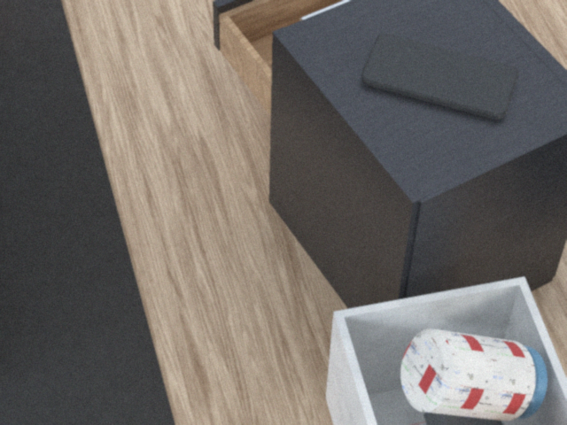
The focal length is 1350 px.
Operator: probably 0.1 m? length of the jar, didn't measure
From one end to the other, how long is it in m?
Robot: 0.14
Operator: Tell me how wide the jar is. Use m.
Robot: 0.08
